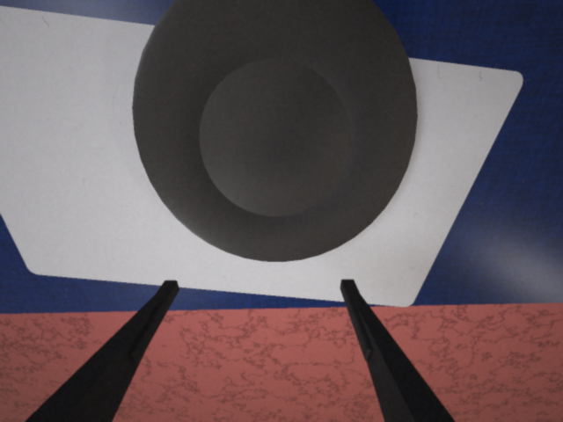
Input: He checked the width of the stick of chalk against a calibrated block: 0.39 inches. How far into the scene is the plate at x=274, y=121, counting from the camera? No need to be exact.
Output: 7 inches
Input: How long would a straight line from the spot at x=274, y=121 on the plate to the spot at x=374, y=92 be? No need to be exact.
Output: 3 inches
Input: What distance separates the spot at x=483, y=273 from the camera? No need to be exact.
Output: 10 inches
